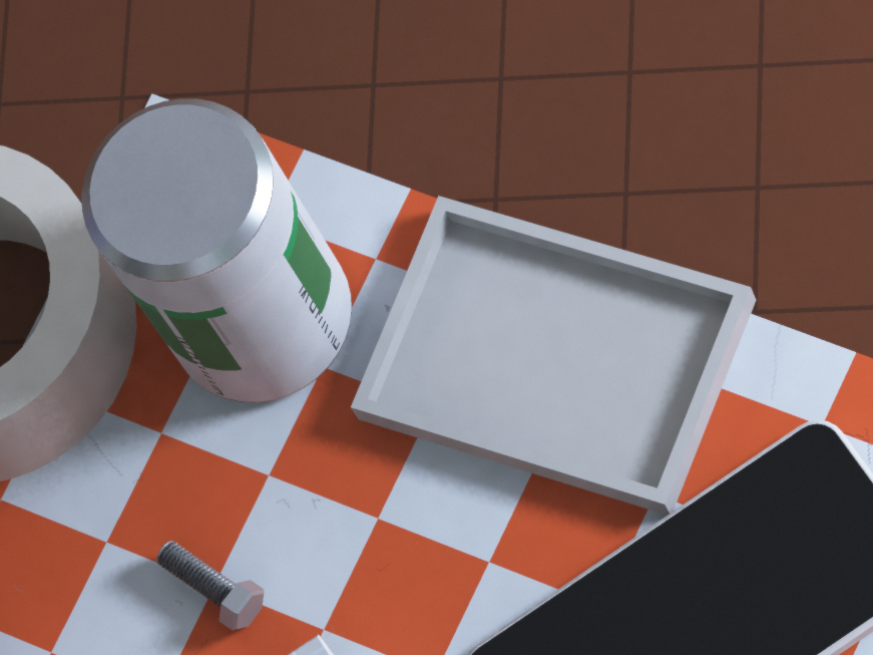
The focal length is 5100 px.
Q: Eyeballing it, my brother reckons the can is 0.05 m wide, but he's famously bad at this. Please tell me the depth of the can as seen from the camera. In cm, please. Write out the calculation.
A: Actual size ≈ 6.5 cm
Edges: (140, 306), (296, 195)
Size in pixels = sqrt((296 - 140)^2 + (306 - 195)^2) = 191 px
Depth = focal length * actual size / size in pixels = 5100 * 6.5 / 191 = 173.6 cm
